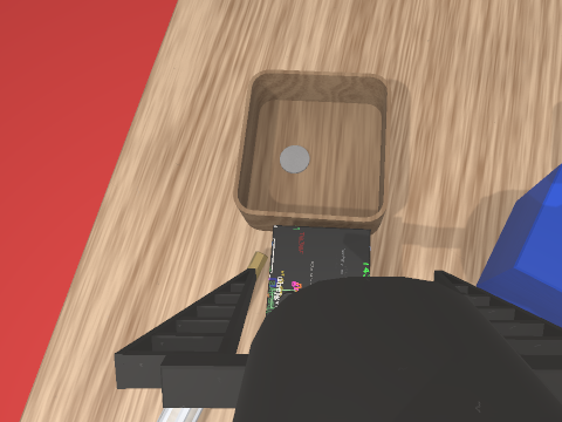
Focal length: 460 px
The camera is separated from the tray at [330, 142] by 30.4 cm.
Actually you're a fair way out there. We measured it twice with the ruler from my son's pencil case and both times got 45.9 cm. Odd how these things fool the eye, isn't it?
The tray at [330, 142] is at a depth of 45.9 cm.
